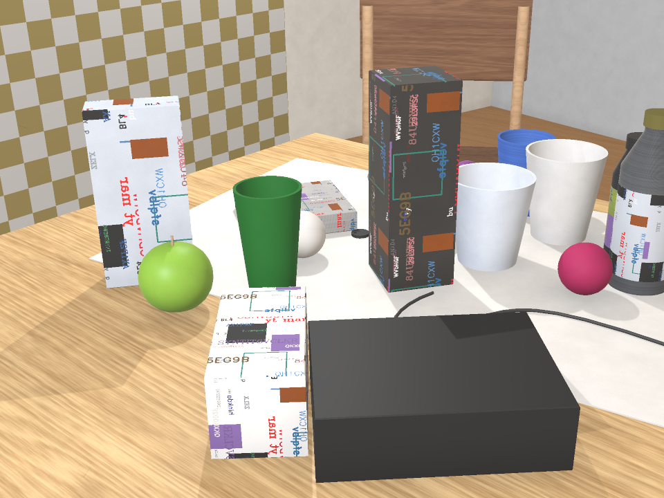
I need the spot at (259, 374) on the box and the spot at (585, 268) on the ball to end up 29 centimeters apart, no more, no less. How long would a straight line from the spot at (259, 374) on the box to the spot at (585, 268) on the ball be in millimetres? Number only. 373
